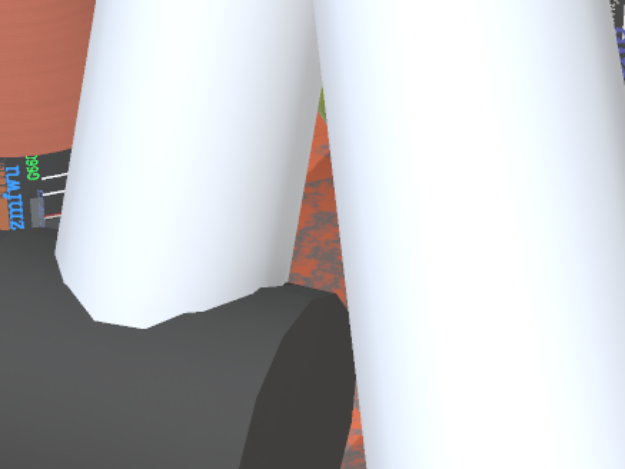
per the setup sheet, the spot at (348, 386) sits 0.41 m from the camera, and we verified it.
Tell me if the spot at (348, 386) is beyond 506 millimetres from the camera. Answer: No
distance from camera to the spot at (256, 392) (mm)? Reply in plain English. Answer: It's 368 millimetres away.
